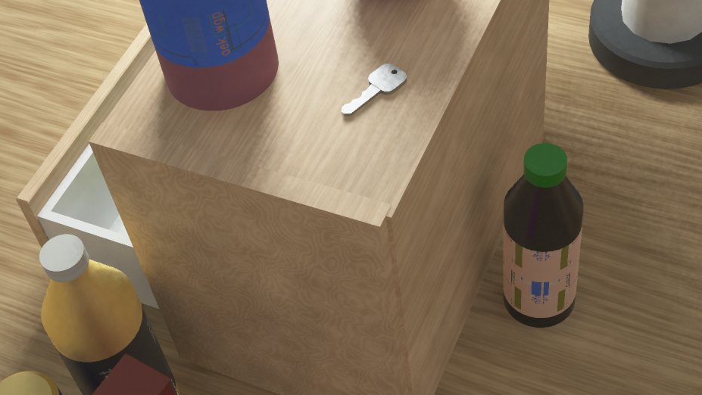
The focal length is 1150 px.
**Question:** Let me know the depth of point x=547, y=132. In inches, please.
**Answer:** 41.4 inches

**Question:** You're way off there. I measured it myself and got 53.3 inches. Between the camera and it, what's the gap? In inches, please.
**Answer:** 53.3 inches

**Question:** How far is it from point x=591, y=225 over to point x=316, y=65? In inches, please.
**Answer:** 17.5 inches

